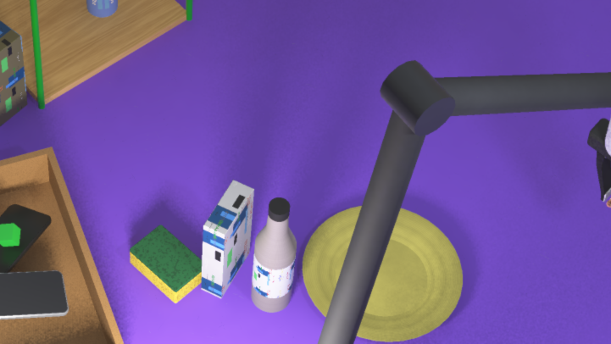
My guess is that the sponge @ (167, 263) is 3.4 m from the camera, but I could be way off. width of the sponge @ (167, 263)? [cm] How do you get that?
Depth: about 249.1 cm
Edges: (151, 281), (184, 245)
Apparent span = sqrt((184 - 151)^2 + (281 - 245)^2) = 49 px
Focal length: about 1670 px
True span = depth * apparent span / focal length = 249.1 * 49 / 1670 = 7.3 cm
